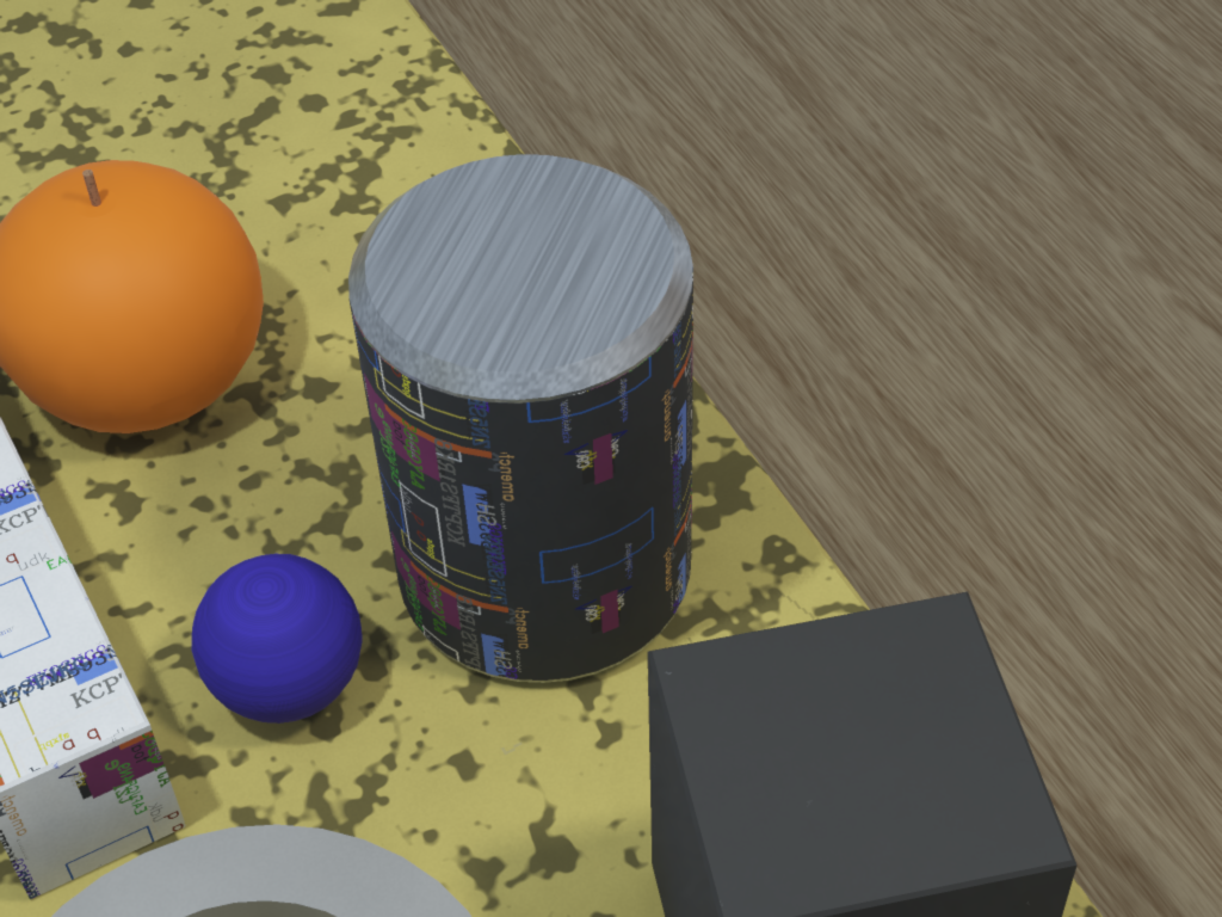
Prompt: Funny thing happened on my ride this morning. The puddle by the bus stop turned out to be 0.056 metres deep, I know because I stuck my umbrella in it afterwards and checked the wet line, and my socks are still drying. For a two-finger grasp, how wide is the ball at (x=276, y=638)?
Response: 0.039 metres

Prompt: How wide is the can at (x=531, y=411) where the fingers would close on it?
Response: 0.071 metres

